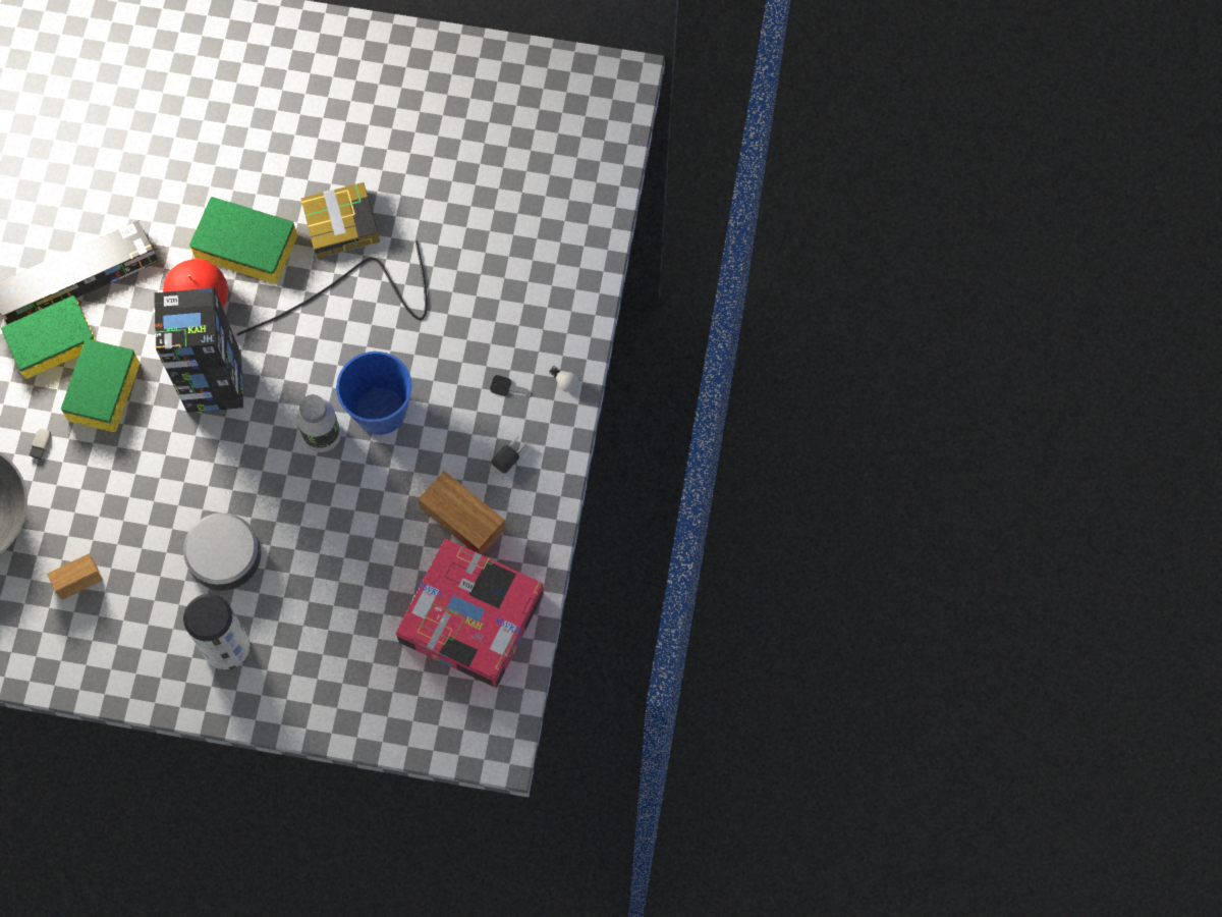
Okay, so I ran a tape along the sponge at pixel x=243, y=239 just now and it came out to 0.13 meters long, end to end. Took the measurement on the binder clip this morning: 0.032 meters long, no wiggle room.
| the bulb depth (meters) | 2.88 |
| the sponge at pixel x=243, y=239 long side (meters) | 0.13 |
